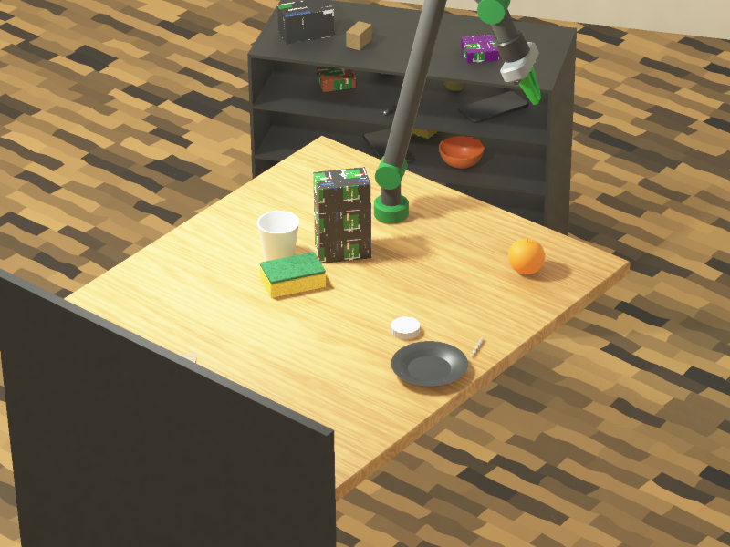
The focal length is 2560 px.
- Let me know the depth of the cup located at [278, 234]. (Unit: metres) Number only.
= 4.9
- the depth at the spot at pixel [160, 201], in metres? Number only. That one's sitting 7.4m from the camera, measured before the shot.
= 7.4
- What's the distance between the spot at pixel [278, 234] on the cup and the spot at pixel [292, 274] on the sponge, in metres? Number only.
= 0.1
